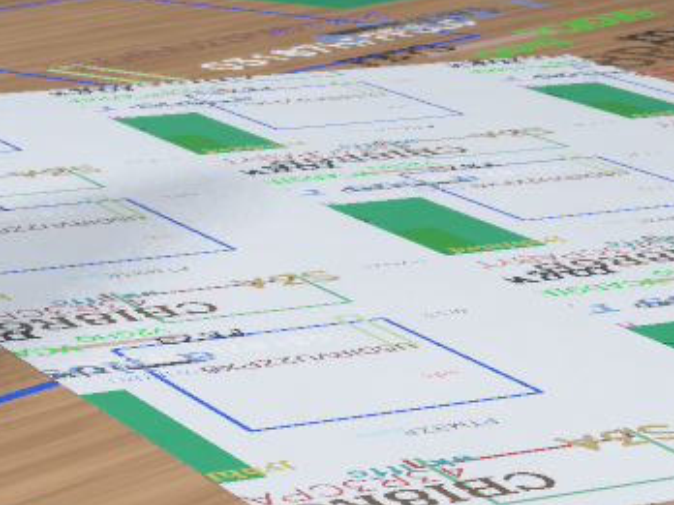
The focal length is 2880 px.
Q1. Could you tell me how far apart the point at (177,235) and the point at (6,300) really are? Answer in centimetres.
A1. 5.1 cm

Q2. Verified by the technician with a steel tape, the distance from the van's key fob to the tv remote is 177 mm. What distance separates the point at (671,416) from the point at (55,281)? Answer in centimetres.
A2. 11.1 cm

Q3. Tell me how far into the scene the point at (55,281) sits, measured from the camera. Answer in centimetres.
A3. 43.3 cm

